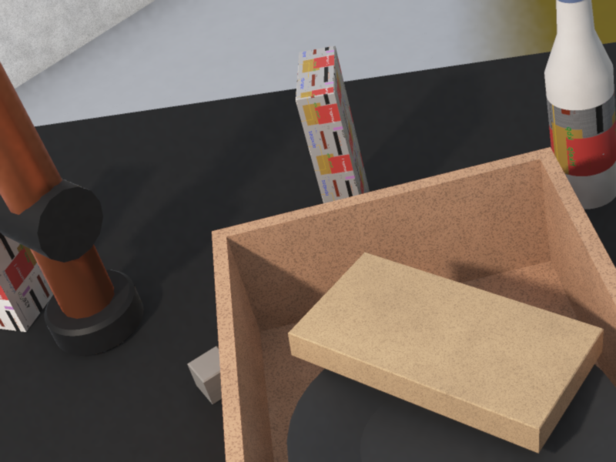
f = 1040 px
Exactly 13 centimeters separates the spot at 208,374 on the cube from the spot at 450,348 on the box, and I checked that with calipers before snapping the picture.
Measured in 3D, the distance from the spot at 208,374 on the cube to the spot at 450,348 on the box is 13 centimeters.
